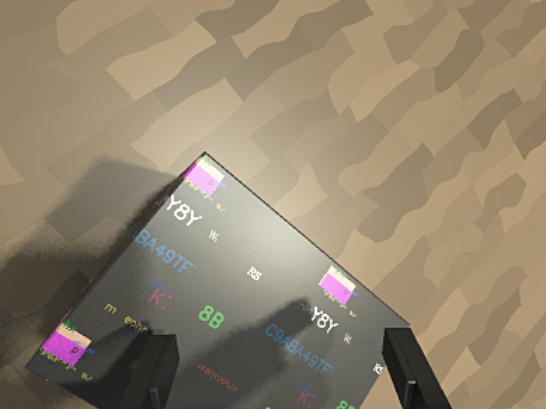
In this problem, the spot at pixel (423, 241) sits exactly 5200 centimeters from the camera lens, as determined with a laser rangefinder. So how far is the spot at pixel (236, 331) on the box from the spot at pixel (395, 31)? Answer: roughly 24.8 centimeters
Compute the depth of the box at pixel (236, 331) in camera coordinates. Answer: Around 13.2 centimeters.
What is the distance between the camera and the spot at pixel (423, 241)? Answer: Roughly 28.4 centimeters. The 5200 centimeters figure must have the wrong number or unit.
